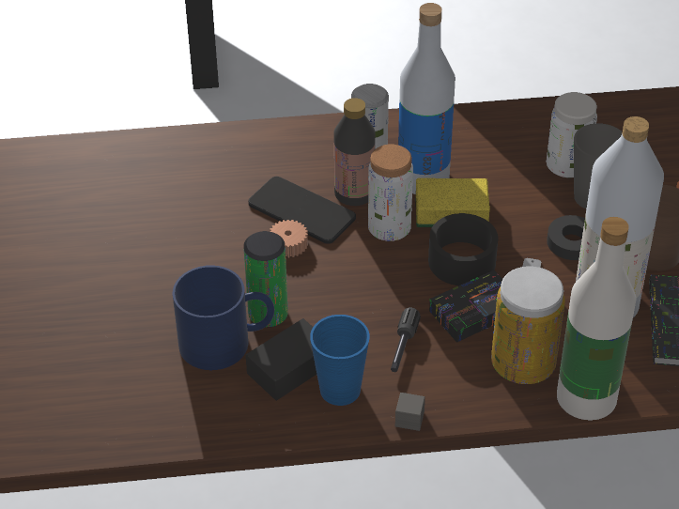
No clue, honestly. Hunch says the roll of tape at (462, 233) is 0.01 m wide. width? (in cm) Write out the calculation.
Distance from the camera: about 204.9 cm
Edges: (429, 249), (496, 249)
Size in the image = 496 - 429 = 67 px
Focal length: about 1520 px
Real size = distance from the camera * size in the image / focal length = 204.9 * 67 / 1520 = 9.0 cm
